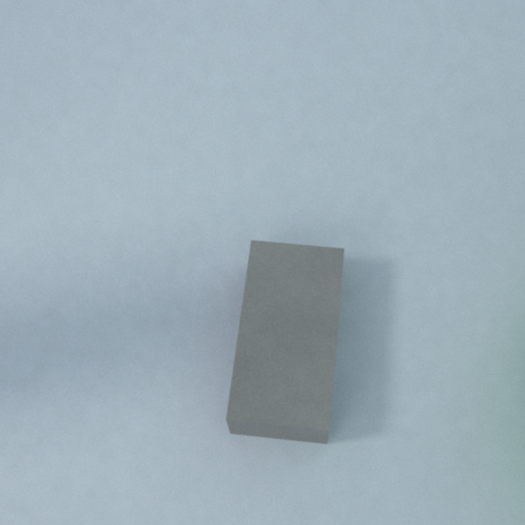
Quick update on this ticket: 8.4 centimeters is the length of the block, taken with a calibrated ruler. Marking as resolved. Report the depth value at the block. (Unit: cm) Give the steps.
Physical size ≈ 8.4 cm (given)
Edges: (276, 438), (296, 244)
Size in pixels = sqrt((296 - 276)^2 + (438 - 244)^2) = 195 px
Focal length ≈ 730 px
Depth = focal length * physical size / size in pixels = 730 * 8.4 / 195 = 31.4 cm
